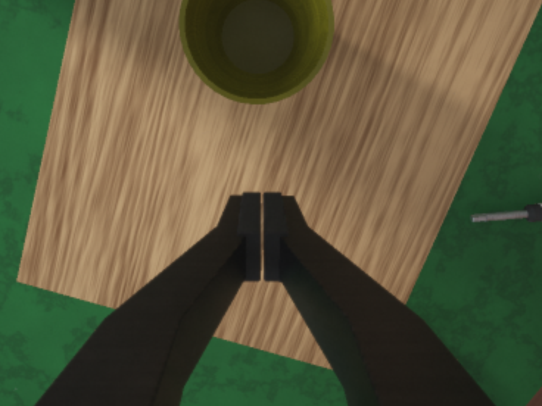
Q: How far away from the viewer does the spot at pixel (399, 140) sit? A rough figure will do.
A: 29 centimetres.
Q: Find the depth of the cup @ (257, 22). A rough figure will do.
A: 26 centimetres.
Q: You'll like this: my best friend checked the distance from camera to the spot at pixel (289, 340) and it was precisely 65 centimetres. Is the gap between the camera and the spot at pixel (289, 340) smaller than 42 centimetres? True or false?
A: False.
